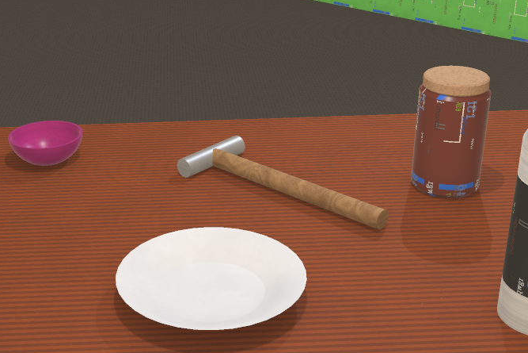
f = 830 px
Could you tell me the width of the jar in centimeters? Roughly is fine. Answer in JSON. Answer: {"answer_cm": 8}
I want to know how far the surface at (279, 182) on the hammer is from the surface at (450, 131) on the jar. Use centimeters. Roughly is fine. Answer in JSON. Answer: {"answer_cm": 22}
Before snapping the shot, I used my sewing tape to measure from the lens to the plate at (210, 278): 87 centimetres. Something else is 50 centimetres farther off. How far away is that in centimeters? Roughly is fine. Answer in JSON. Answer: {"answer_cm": 137}
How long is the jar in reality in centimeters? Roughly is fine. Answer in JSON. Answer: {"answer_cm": 16}
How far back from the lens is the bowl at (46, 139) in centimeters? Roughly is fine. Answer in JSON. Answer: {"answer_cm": 120}
